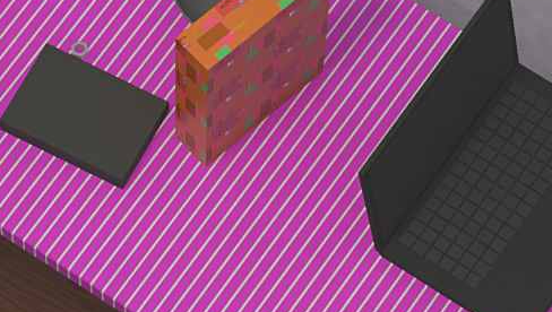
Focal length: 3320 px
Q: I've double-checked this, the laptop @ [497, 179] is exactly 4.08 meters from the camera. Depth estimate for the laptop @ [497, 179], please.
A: 4.08 meters.
